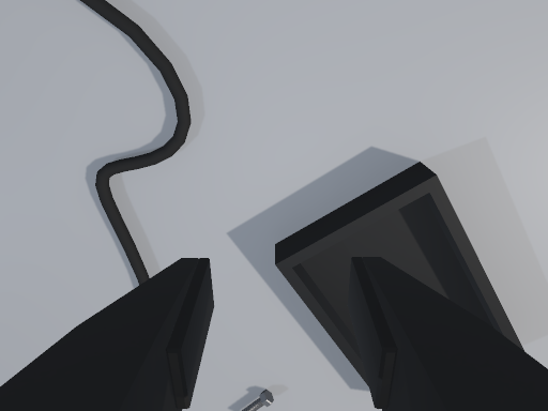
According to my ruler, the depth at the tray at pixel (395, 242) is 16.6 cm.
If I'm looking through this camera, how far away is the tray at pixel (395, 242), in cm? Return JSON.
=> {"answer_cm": 16.6}
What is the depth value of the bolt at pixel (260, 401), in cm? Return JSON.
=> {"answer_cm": 20.3}
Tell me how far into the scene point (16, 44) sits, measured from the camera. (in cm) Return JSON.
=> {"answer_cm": 13.5}
